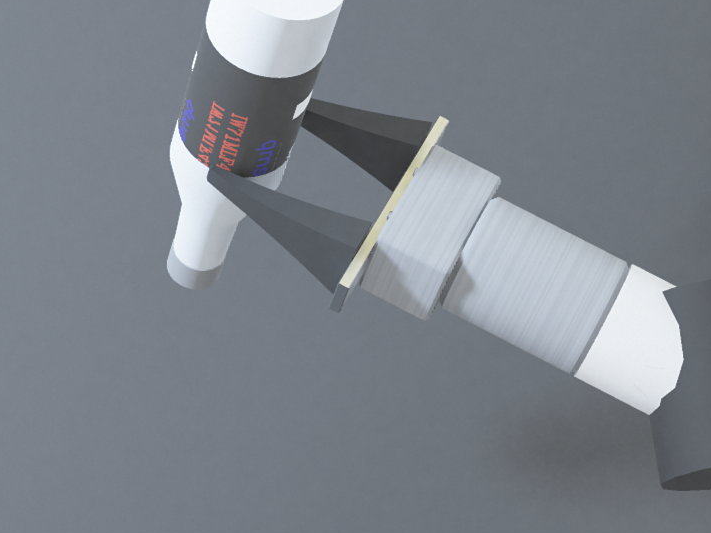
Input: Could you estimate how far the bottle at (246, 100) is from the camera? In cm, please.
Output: 103.8 cm.
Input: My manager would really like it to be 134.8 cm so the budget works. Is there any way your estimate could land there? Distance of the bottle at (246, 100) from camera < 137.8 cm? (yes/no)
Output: Yes.
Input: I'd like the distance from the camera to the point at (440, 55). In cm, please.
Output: 146.7 cm.
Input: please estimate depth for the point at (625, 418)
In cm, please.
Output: 140.2 cm.
